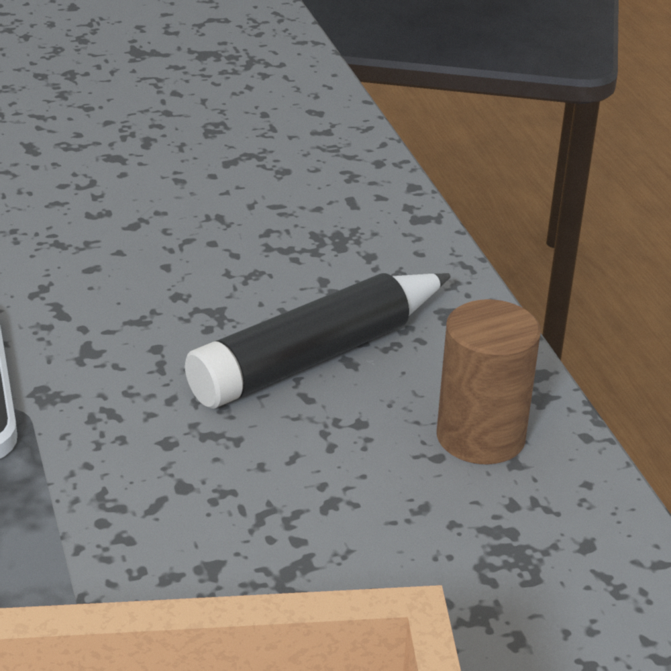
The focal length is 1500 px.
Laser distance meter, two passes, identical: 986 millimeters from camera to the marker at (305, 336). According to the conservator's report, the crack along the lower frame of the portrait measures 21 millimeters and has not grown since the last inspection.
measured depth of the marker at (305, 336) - 986 millimeters.
